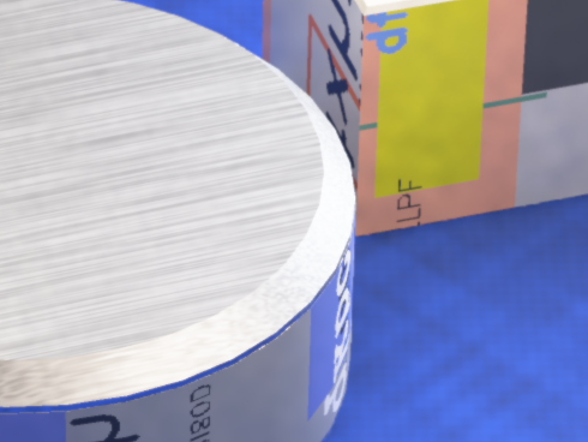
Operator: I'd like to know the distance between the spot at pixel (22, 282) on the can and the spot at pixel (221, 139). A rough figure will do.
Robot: about 4 centimetres
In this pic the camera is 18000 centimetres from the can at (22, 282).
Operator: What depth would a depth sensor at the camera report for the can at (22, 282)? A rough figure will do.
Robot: About 61 centimetres, going by the photo. Is 18000 centimetres a typo?
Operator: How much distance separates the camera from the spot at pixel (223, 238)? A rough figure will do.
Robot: about 61 centimetres
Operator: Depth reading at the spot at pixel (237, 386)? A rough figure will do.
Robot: about 61 centimetres
